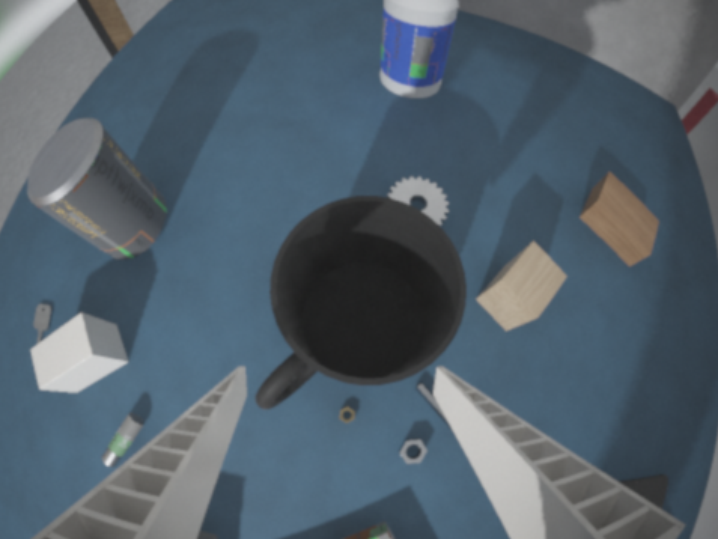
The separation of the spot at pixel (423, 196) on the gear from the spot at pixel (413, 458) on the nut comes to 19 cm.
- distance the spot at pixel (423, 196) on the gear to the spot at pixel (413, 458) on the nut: 19 cm
